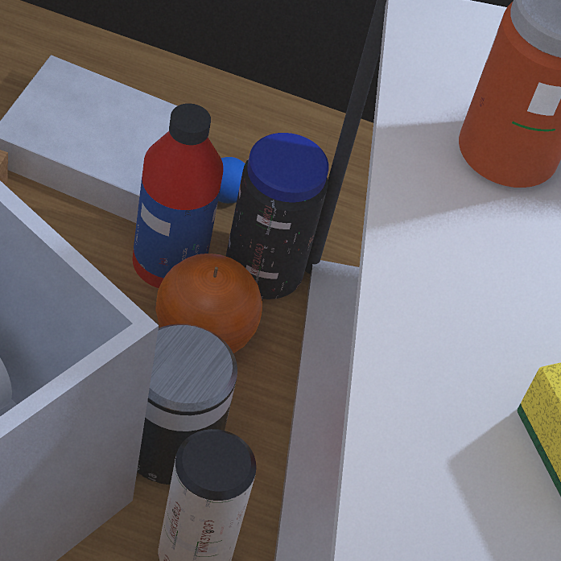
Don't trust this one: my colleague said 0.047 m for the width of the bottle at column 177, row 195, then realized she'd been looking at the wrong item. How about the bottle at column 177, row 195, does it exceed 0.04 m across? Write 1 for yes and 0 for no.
1
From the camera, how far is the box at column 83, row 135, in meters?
Measured from the camera, the box at column 83, row 135 is 1.206 m away.
